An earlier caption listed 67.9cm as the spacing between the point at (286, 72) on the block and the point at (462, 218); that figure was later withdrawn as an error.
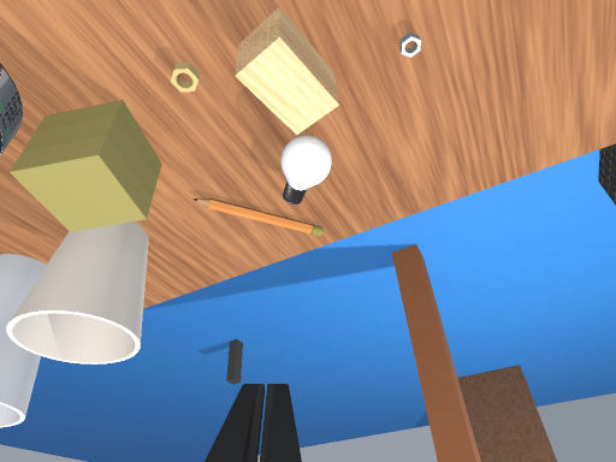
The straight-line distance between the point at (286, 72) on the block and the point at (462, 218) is 166.5cm.
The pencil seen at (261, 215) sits 29.7cm from the camera.
